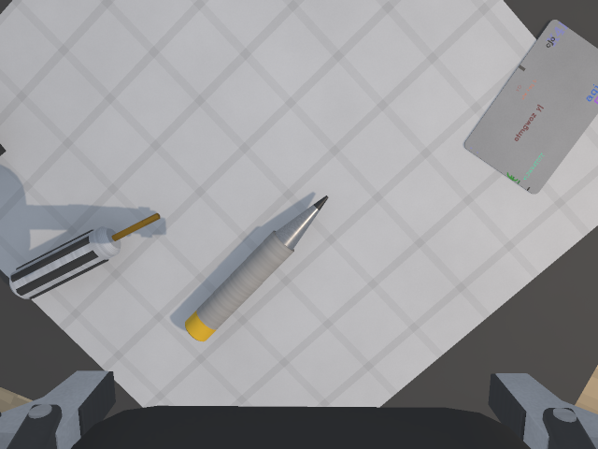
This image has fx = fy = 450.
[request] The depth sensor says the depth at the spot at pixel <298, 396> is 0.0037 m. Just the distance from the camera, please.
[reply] About 0.295 m, going by the photo. Is 0.0037 m a typo?
